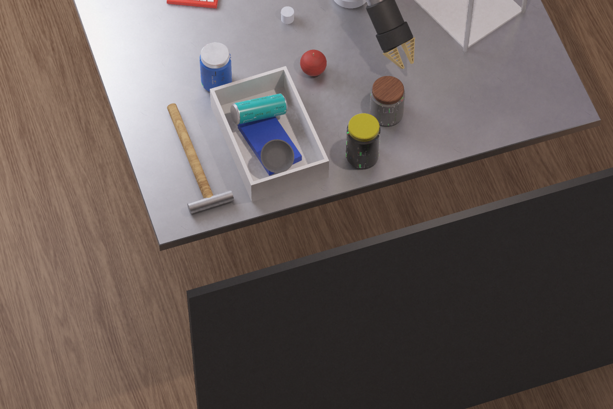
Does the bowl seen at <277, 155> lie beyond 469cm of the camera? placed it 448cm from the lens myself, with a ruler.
No.
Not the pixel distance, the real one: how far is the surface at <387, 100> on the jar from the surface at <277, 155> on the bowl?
27cm.
